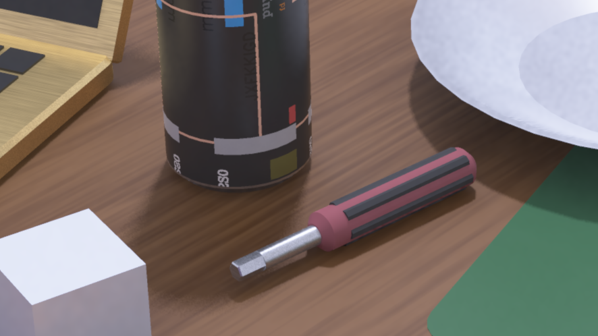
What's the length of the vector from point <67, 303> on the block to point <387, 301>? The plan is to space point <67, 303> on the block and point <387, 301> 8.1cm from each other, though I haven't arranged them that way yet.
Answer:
11.2cm
